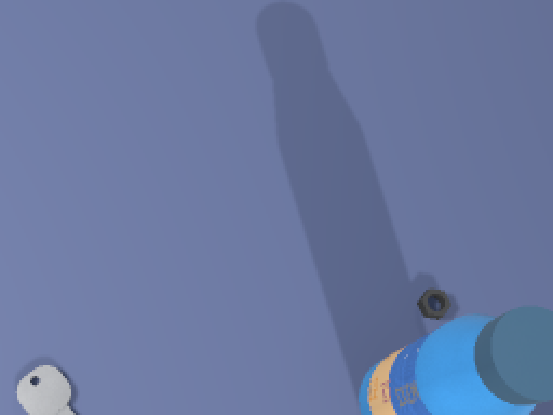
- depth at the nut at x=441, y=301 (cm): 38.6
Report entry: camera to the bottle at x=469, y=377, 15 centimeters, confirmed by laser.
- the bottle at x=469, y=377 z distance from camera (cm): 15
